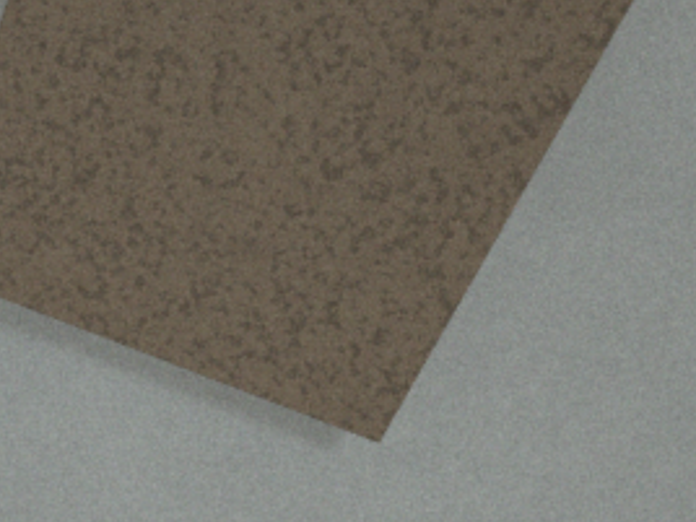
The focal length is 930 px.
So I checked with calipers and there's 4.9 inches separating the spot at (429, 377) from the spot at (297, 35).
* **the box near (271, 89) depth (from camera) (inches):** 9.3
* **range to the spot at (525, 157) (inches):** 9.7
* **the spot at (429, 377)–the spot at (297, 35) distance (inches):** 4.9
